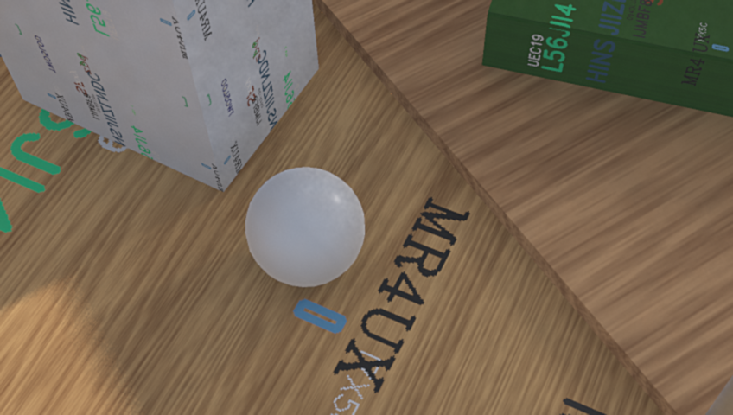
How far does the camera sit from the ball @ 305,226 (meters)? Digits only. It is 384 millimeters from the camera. 0.384
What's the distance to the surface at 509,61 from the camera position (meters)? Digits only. 0.473
